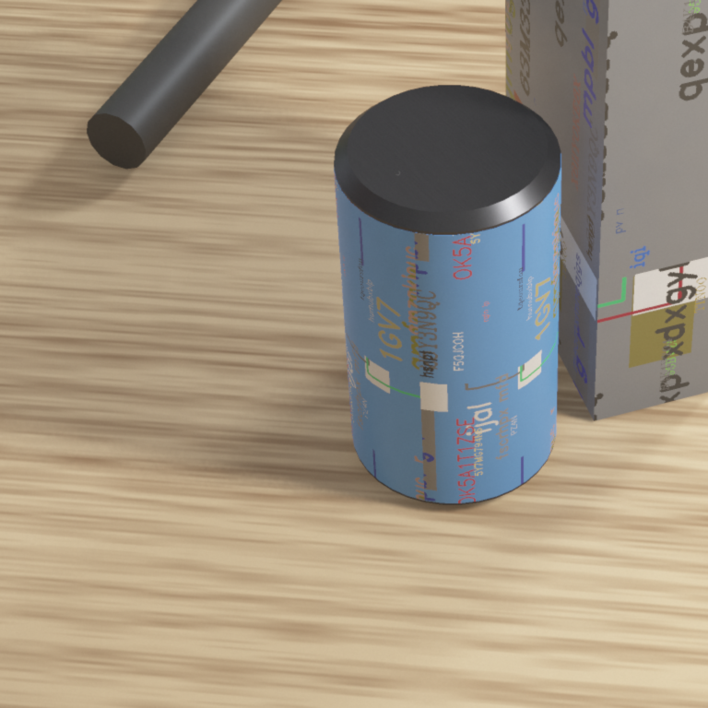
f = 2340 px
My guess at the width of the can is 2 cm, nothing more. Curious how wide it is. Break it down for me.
Depth ≈ 69.9 cm
Endpoints: (342, 295), (558, 295)
Size in the image = 558 - 342 = 216 px
Physical size = depth · size in the image / focal length = 69.9 · 216 / 2340 = 6.5 cm
